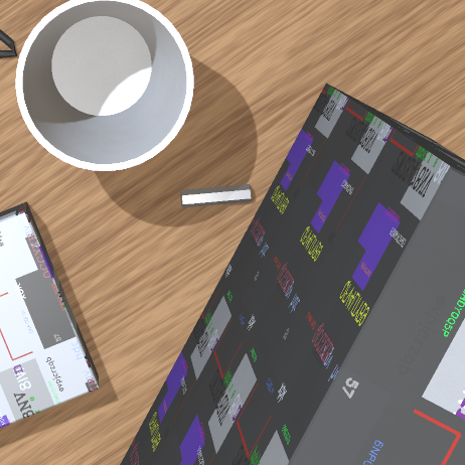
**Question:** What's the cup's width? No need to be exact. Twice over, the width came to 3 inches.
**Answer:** 3 inches

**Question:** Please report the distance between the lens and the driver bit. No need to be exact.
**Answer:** 38 inches

